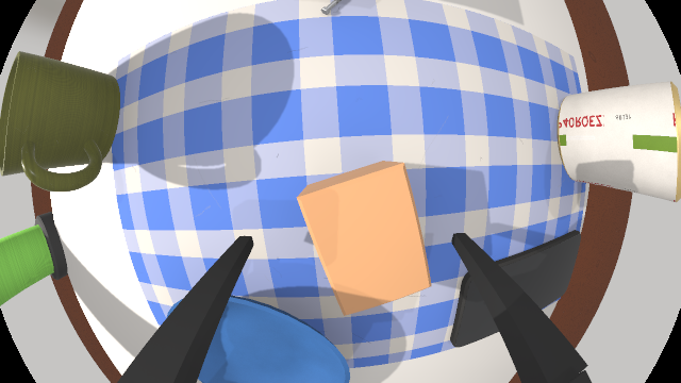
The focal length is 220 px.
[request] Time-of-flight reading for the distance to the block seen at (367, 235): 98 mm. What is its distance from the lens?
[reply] That's 98 mm.
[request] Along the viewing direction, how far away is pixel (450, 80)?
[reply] It's 133 mm away.
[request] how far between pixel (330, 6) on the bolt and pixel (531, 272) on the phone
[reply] Straight line: 284 mm.
